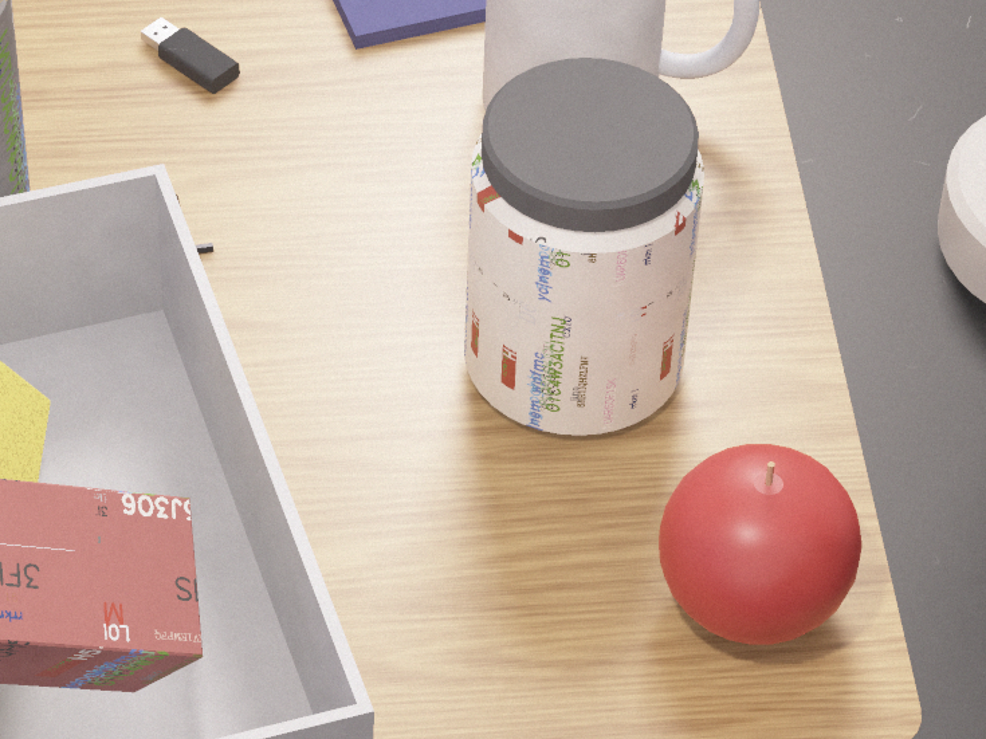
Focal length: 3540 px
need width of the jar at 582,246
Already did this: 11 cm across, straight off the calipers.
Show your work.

Real size ≈ 11.0 cm (your figure)
No estimate is needed, so the answer is 11.0 cm.
